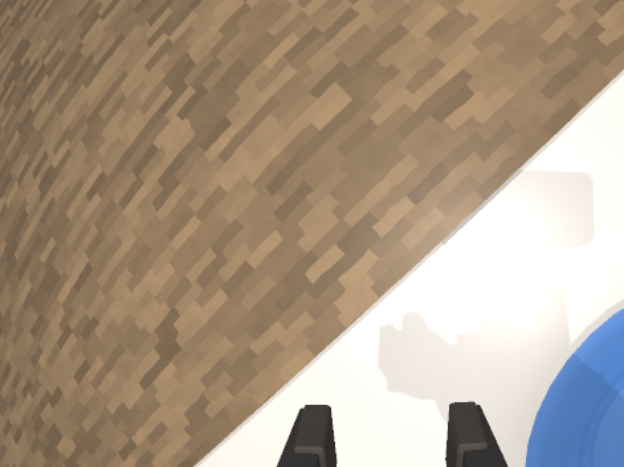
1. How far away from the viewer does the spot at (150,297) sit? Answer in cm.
100.2 cm
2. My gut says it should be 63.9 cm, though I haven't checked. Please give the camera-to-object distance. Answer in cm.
100.2 cm
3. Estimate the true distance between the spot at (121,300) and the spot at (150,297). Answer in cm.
9.8 cm
